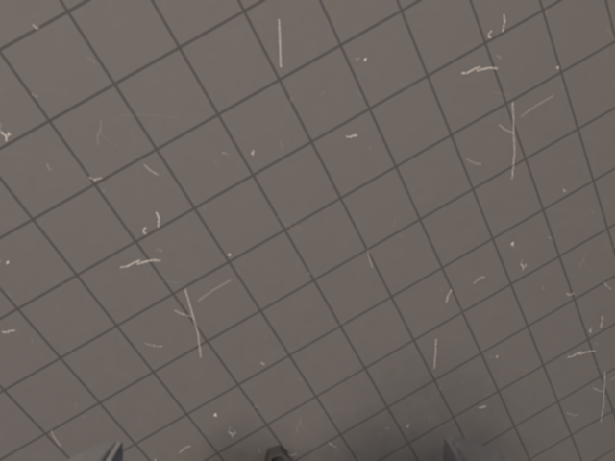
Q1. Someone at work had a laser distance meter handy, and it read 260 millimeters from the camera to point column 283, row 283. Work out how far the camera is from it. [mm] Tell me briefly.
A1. Based on your figure, 260 millimeters.

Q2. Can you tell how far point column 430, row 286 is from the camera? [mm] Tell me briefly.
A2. Depth: 279 millimeters.

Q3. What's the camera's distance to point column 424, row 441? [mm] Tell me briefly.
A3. That's 312 millimeters.

